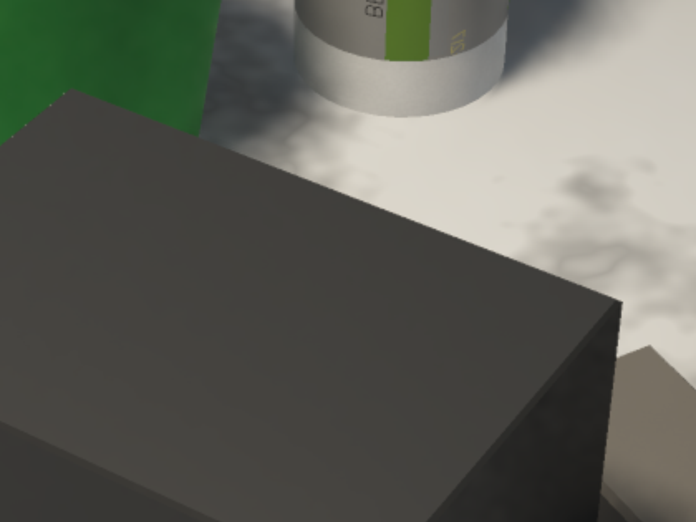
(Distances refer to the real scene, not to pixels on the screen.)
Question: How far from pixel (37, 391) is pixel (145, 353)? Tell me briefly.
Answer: As the crow flies, pixel (145, 353) to pixel (37, 391) is 19 mm.

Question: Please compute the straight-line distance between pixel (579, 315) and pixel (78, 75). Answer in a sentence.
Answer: The segment joining pixel (579, 315) and pixel (78, 75) has a length of 150 mm.

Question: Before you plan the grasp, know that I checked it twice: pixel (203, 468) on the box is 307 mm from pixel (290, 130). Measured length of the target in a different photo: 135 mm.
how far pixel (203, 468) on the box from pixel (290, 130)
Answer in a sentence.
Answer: The vector from pixel (203, 468) on the box to pixel (290, 130) has a length of 307 mm.

